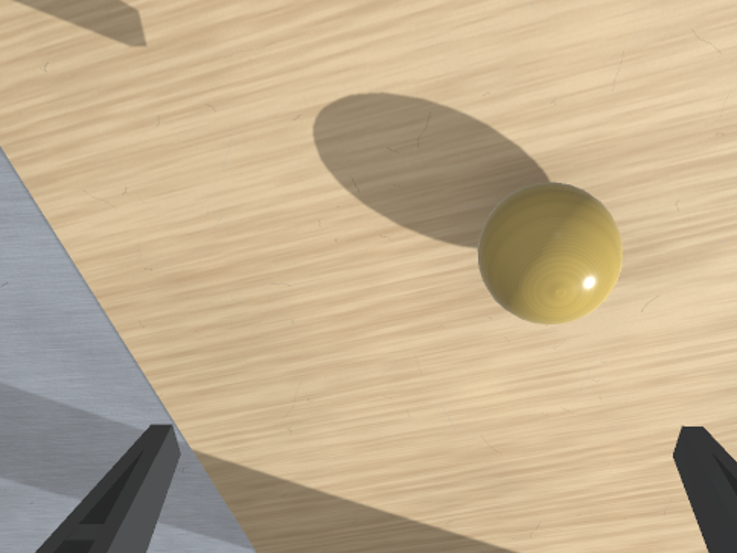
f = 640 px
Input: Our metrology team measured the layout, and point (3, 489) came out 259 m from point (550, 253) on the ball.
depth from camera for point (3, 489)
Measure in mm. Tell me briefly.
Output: Somewhere near 287 mm.
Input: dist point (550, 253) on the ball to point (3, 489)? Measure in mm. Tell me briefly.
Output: About 259 mm, going by the photo. Is 259 m a typo?
